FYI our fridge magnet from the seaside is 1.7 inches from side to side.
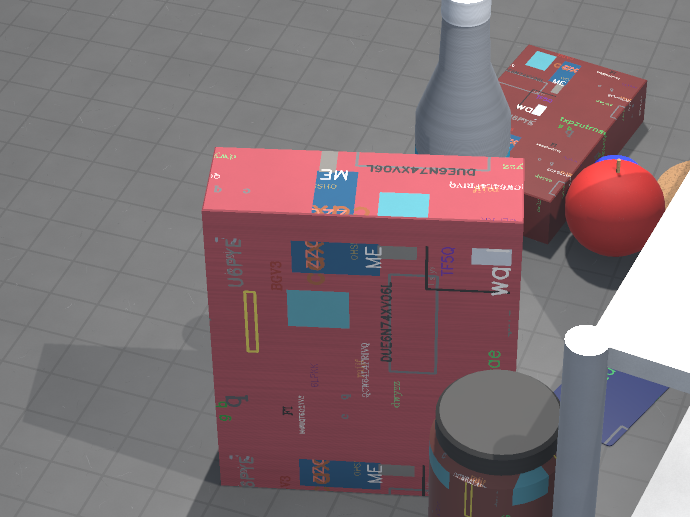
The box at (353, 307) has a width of 6.7 inches.
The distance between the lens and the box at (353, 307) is 45.1 inches.
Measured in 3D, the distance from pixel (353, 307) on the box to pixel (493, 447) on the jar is 5.3 inches.
